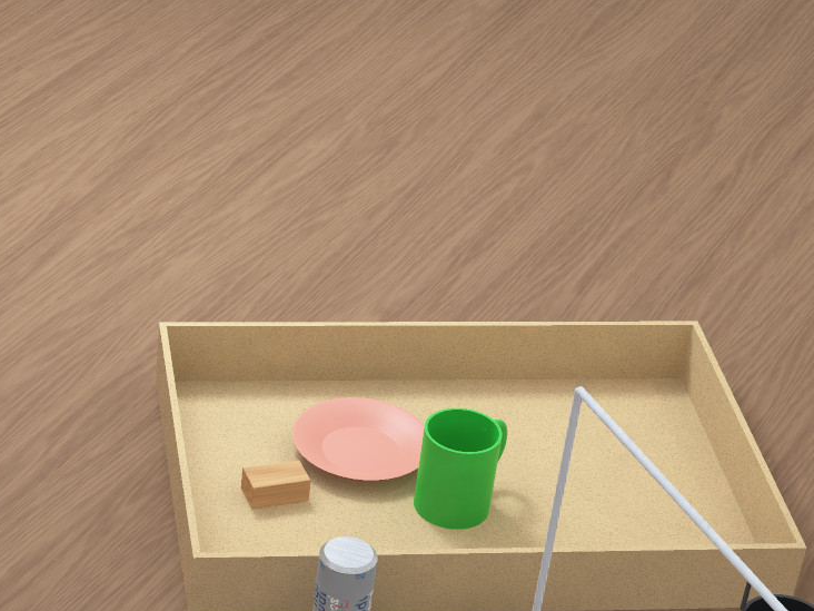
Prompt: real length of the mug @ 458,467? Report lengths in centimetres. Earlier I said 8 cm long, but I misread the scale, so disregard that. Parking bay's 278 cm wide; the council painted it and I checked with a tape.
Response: Roughly 12 cm.

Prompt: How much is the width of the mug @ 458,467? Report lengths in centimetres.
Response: Roughly 8 cm.

